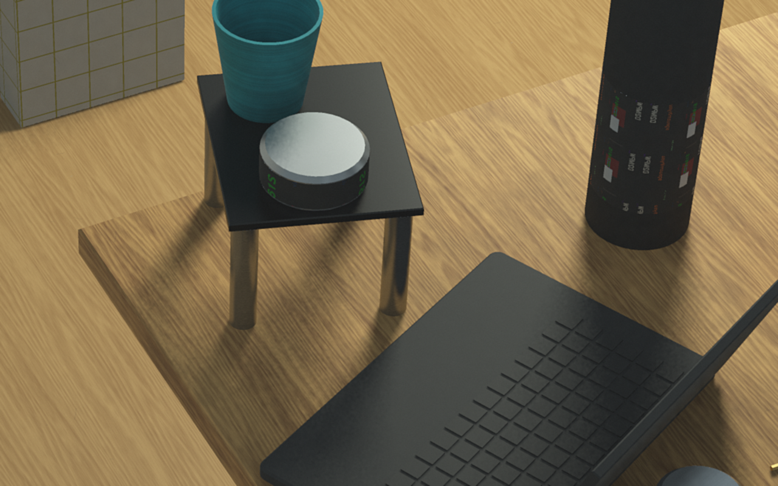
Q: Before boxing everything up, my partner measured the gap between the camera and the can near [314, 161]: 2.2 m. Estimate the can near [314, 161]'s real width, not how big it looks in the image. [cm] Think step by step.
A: Distance from the camera ≈ 220.0 cm (your figure)
Edge pixels: (259, 161), (369, 161)
Size in pixels = 369 − 259 = 110 px
Focal length ≈ 2880 px
Physical size = distance from the camera × size in pixels ÷ focal length = 220.0 × 110 ÷ 2880 = 8.4 cm
